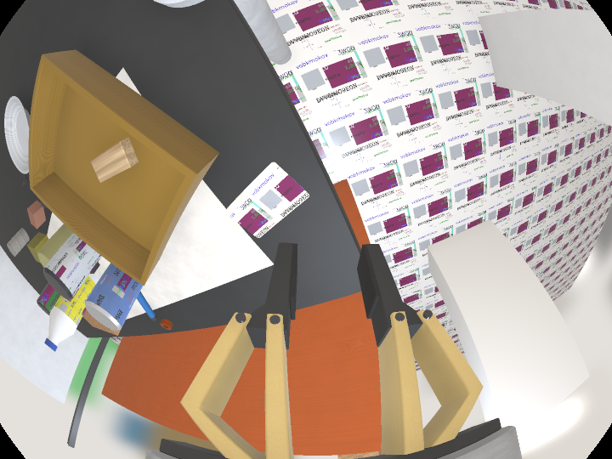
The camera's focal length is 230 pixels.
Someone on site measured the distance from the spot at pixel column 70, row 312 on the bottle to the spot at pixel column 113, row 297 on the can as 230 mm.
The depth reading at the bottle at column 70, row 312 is 251 mm.
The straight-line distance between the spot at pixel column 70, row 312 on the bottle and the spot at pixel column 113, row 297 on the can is 230 mm.
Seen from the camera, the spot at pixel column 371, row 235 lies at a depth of 1322 mm.
